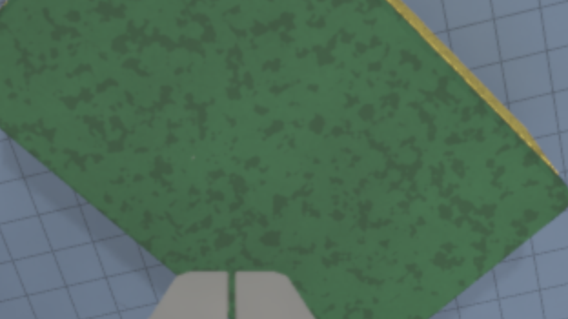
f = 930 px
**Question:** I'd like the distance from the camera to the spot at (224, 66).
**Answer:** 15 cm.

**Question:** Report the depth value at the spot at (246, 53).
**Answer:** 15 cm.

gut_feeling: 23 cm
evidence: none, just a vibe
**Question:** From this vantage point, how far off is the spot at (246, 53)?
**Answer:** 15 cm.

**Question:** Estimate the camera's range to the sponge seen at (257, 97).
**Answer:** 15 cm.

